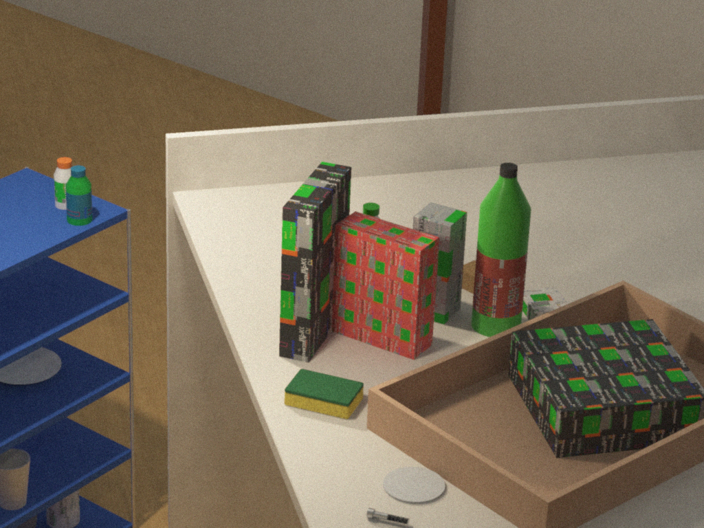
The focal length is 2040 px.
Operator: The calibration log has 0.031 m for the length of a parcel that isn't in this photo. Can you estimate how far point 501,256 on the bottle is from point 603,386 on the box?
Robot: 0.34 m.
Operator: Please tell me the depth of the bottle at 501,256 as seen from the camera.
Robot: 3.49 m.
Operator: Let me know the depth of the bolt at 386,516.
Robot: 3.06 m.
